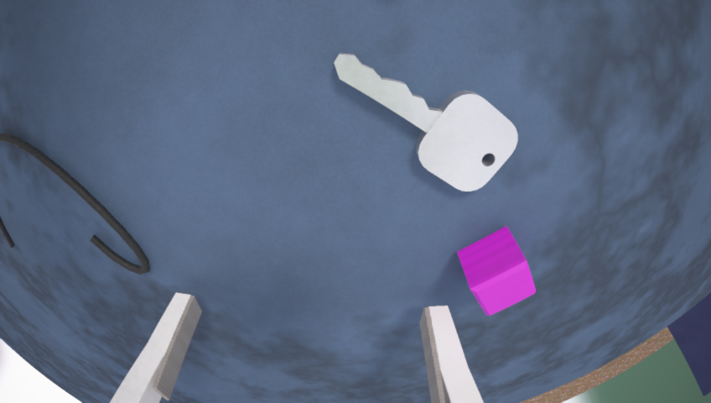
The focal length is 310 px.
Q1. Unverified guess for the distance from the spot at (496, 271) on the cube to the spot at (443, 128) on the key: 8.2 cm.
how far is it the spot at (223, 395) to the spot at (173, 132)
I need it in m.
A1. 0.207

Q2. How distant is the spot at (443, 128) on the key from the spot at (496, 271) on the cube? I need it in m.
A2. 0.045

